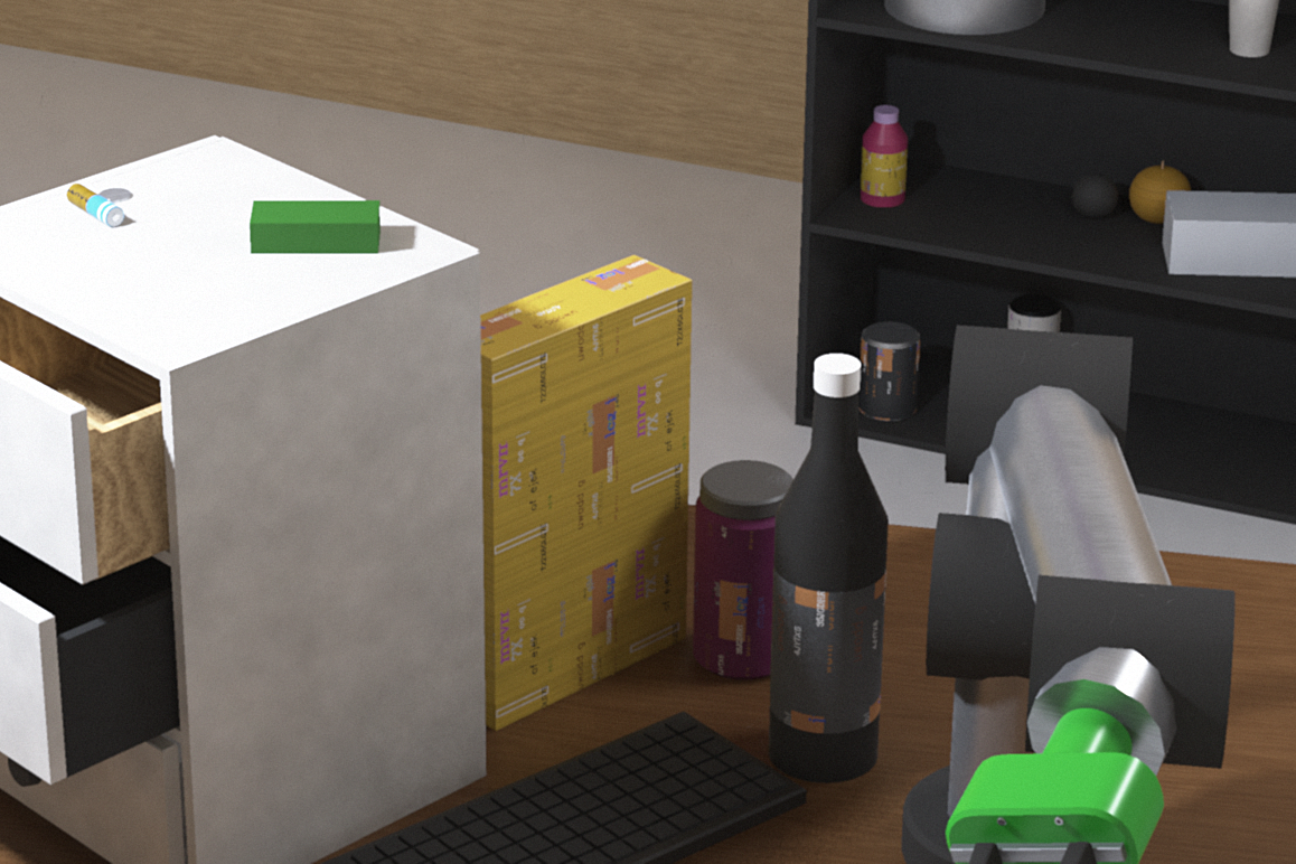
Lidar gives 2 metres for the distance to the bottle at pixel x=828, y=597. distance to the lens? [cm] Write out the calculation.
Distance = 200.0 cm, as given
So the depth is 200.0 cm.
